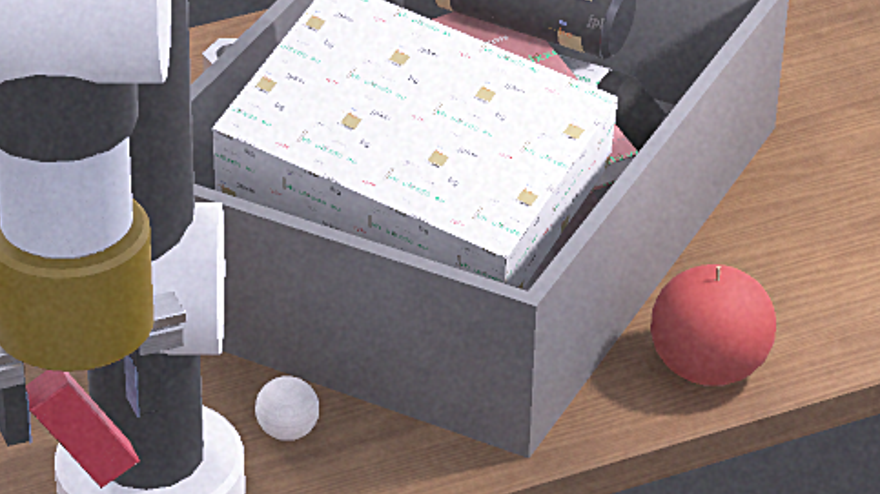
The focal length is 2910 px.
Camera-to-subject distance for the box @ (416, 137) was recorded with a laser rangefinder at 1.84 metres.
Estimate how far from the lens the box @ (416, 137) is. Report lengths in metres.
1.84 metres
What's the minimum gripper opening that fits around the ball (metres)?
approx. 0.04 metres
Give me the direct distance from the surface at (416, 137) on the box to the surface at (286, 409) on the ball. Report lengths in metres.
approx. 0.19 metres
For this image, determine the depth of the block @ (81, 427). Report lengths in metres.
approx. 1.33 metres
